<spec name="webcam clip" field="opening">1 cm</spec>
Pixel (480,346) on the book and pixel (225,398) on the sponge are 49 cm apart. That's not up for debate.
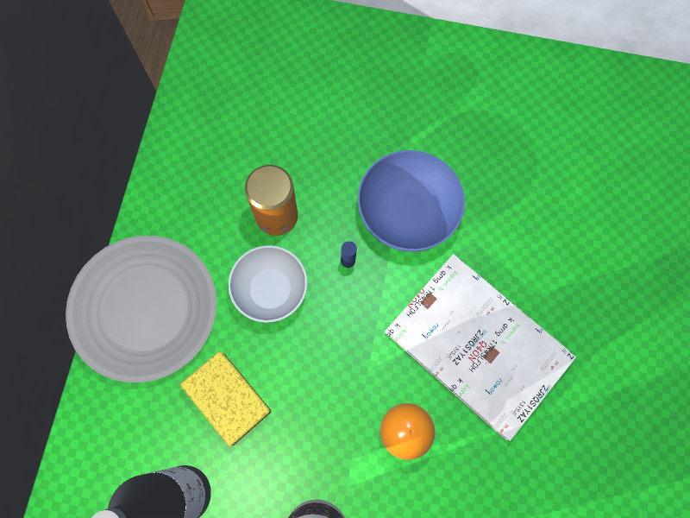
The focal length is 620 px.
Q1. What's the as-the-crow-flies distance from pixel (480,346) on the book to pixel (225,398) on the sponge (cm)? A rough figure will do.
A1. 49

